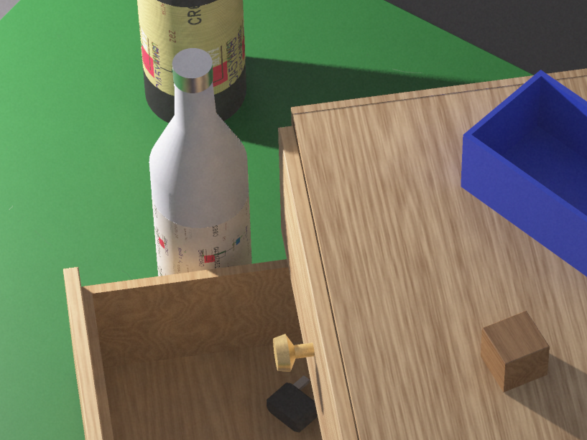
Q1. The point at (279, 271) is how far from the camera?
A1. 2.46 m.

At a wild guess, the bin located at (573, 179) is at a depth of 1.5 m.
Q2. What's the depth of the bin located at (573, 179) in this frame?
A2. 2.29 m or so.

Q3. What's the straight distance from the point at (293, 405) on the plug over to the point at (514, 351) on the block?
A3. Straight line: 0.36 m.

